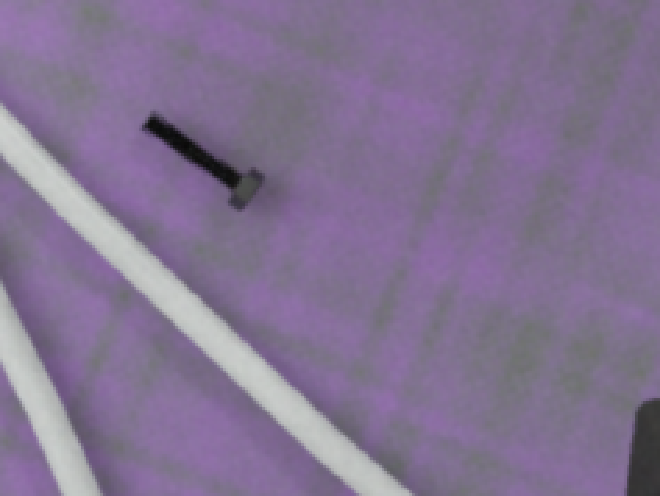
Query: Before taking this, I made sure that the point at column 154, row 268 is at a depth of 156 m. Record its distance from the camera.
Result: I think there's been a mix-up: it looks like 156 millimeters, not 156 m.
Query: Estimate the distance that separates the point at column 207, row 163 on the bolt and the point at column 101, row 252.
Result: 17 millimeters.
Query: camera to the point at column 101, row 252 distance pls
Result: 156 millimeters.
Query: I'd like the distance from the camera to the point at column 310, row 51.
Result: 162 millimeters.
